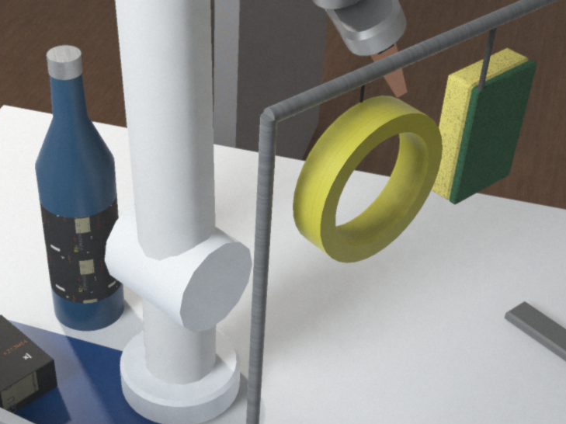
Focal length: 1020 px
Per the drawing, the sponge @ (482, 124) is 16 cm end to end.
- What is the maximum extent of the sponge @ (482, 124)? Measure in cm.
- 16 centimetres
